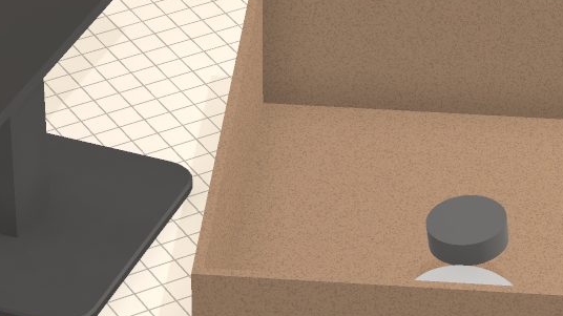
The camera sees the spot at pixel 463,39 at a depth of 2.19m.
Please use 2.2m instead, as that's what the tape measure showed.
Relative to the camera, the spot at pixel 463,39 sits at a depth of 2.2m.
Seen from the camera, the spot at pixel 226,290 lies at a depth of 1.87m.
